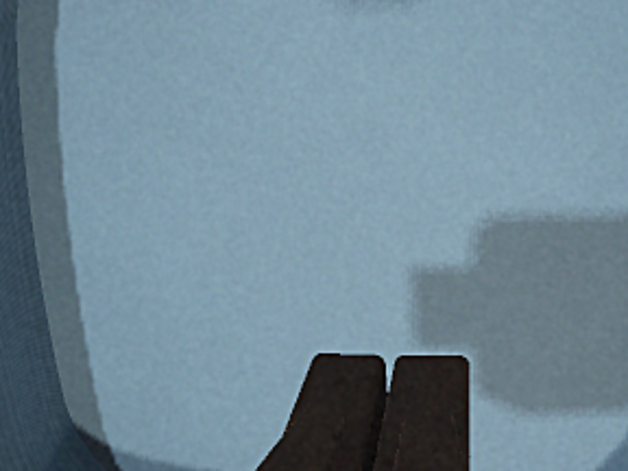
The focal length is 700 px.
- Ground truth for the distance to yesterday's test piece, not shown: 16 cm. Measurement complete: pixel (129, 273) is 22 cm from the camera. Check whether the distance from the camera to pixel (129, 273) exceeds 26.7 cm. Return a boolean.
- false
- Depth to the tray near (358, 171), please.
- 19.1 cm
